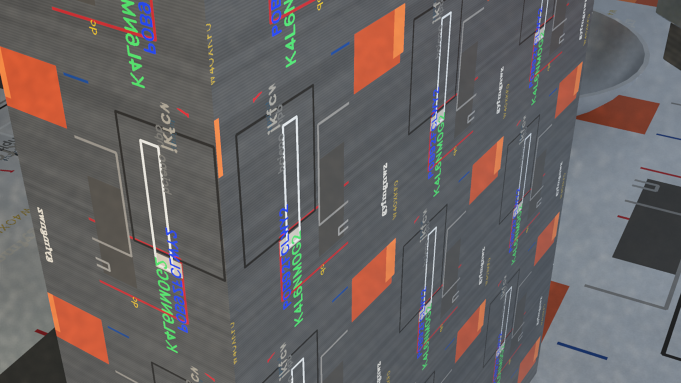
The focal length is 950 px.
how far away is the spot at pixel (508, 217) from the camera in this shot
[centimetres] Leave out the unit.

30

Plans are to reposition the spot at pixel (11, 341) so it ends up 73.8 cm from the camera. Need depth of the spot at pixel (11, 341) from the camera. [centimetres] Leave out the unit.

41.3

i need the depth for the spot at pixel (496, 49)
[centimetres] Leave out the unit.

24.9

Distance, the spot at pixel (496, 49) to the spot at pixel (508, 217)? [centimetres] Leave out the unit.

7

